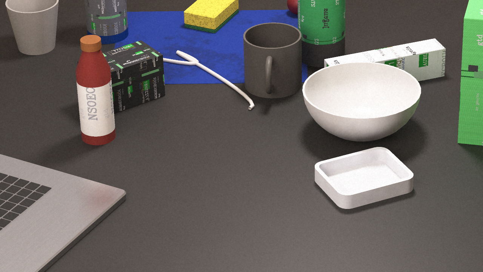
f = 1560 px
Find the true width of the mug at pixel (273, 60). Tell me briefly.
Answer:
The width of the mug at pixel (273, 60) is 0.3ft.
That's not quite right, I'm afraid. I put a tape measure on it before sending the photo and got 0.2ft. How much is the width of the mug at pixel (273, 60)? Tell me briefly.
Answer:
The true width of the mug at pixel (273, 60) is 0.2ft.
